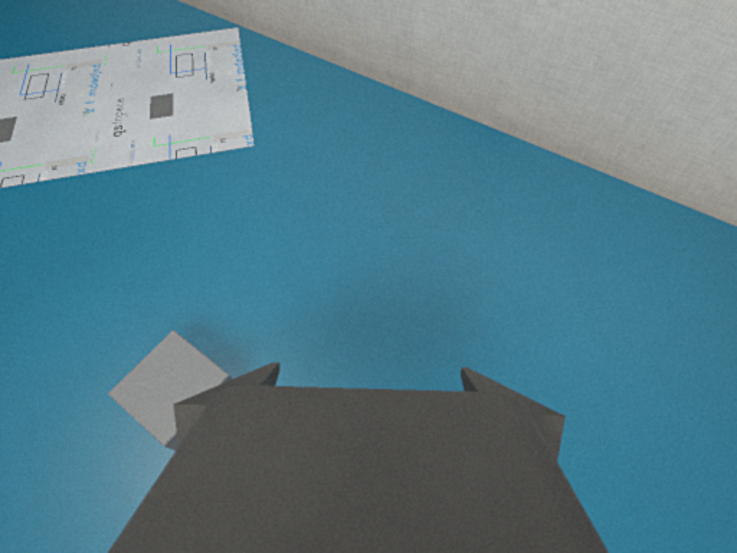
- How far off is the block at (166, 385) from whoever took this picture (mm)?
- About 248 mm.
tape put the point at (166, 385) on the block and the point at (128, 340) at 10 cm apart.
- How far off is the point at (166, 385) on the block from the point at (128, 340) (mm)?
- 100 mm.
